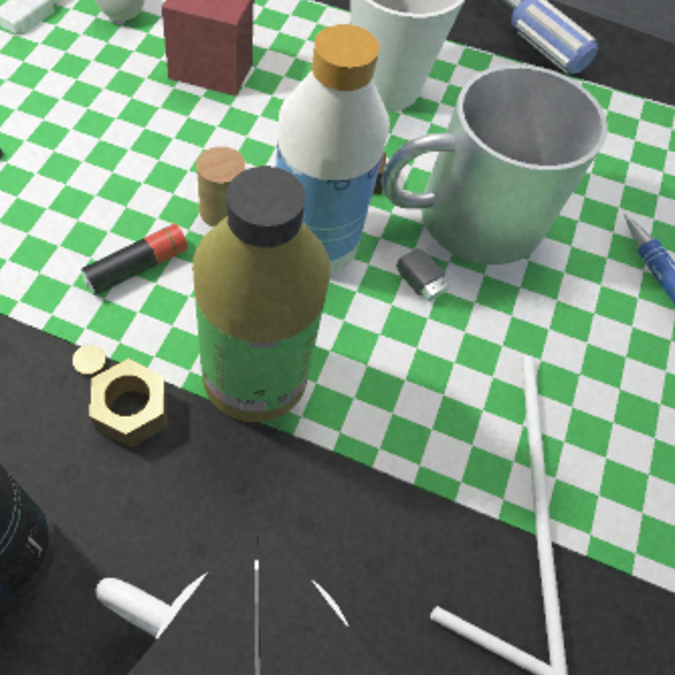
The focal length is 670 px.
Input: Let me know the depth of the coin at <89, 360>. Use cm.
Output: 37.2 centimetres.
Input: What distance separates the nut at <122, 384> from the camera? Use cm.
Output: 36.1 centimetres.
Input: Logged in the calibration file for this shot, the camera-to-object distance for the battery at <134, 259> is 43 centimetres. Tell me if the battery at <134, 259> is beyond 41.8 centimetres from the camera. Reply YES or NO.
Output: YES.
